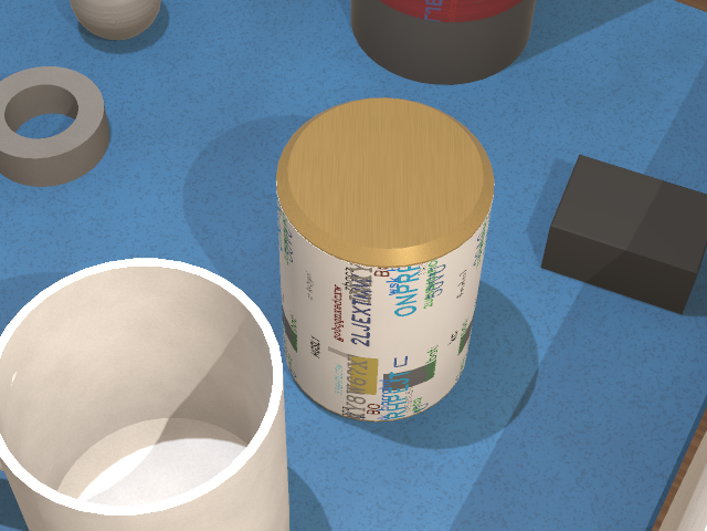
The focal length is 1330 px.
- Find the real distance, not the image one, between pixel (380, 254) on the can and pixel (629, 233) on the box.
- Approximately 147 millimetres
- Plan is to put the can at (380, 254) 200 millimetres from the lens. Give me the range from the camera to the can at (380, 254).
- Approximately 430 millimetres
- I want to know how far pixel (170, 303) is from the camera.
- Approximately 448 millimetres
